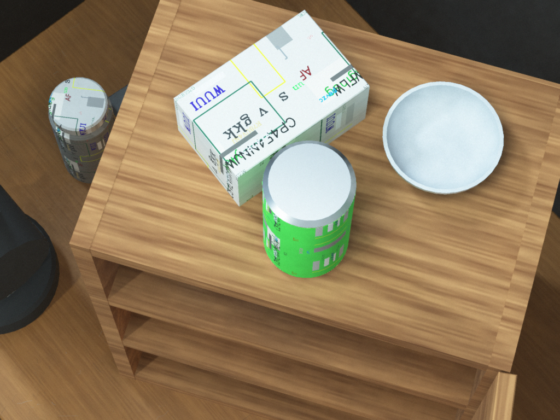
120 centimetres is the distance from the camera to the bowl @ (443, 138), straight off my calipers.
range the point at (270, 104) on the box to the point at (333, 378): 36 centimetres.
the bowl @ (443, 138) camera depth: 120 centimetres.
